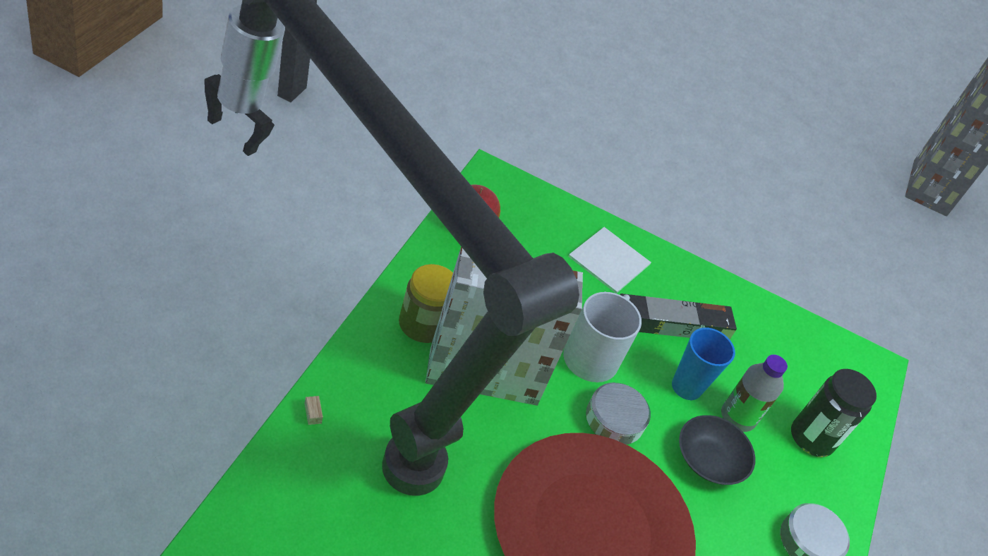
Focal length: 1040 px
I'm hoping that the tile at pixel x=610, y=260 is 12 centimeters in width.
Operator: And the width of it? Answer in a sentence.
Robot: The physical width of the tile at pixel x=610, y=260 comes out to 10 centimeters.
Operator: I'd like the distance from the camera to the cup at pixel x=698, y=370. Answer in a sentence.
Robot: The range from the camera to the cup at pixel x=698, y=370 is 144 centimeters.
